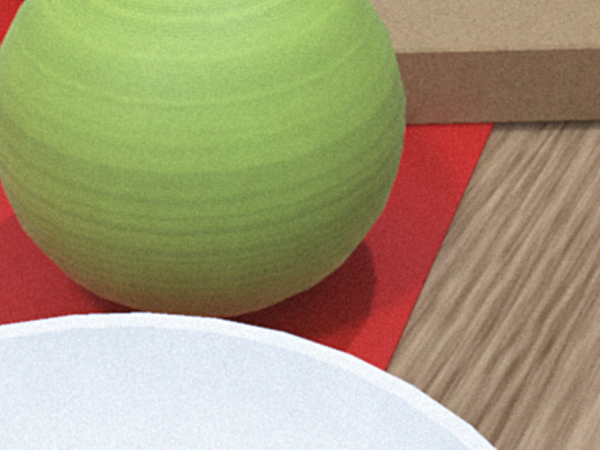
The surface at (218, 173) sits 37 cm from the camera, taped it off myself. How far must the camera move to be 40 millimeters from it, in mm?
330 millimeters
